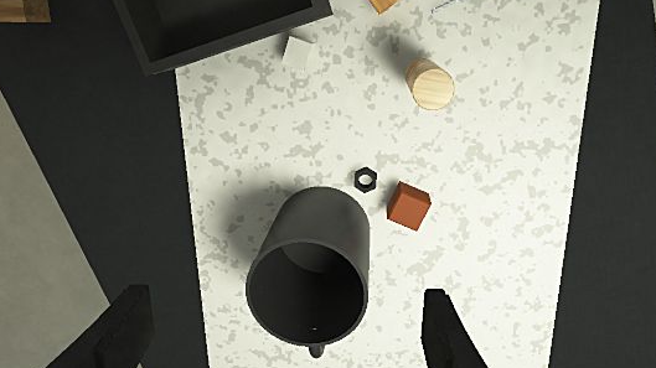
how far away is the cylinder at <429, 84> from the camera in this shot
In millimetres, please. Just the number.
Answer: 315
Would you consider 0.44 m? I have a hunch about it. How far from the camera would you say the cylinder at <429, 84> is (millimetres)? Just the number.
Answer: 315
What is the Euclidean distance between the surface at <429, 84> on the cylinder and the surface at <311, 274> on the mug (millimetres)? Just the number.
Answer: 220
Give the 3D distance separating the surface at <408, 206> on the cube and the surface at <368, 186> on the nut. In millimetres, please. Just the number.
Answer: 41
